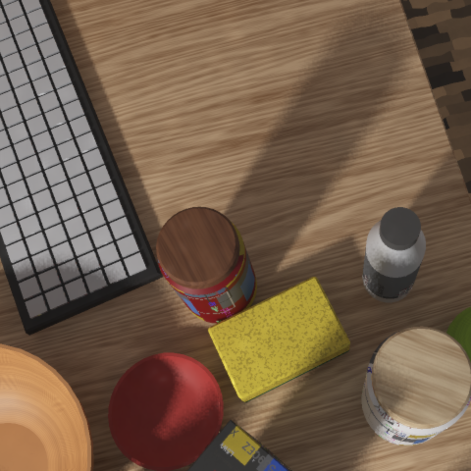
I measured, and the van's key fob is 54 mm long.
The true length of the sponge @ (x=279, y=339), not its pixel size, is 104 mm.
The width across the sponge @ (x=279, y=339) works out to 71 mm.
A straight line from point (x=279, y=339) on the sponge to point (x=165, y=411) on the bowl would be 119 mm long.
